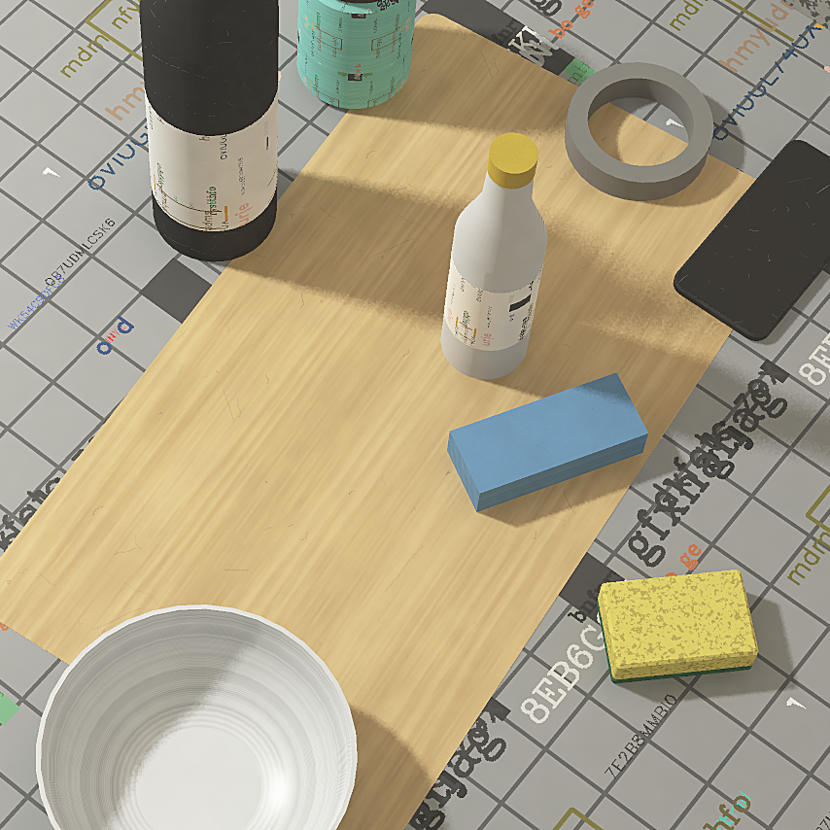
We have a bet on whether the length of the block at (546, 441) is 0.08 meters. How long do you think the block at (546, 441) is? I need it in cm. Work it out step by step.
Distance ≈ 168.1 cm
Endpoints: (458, 473), (636, 409)
Apparent size = sqrt((636 - 458)^2 + (473 - 409)^2) = 189 px
Focal length ≈ 2530 px
Physical size = distance * apparent size / focal length = 168.1 * 189 / 2530 = 12.6 cm
